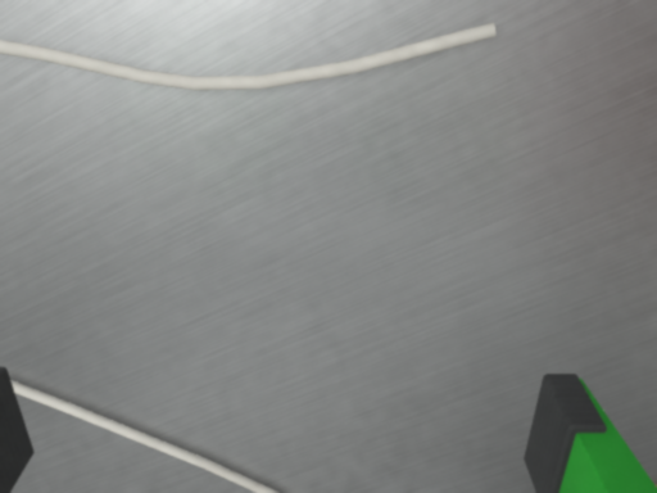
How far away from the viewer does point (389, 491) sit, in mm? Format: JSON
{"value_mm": 237}
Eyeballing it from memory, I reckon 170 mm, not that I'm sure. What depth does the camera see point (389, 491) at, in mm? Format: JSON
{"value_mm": 237}
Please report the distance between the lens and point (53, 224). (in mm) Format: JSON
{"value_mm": 185}
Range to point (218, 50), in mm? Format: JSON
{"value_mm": 159}
